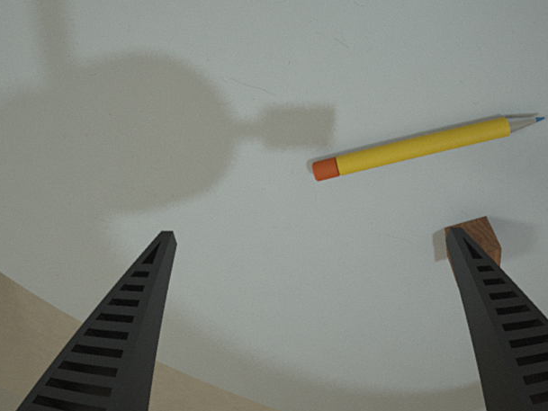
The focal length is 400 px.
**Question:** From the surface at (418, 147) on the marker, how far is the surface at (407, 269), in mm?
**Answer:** roughly 126 millimetres

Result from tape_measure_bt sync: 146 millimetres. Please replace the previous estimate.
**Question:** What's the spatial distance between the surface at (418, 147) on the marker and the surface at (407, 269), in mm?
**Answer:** 146 millimetres

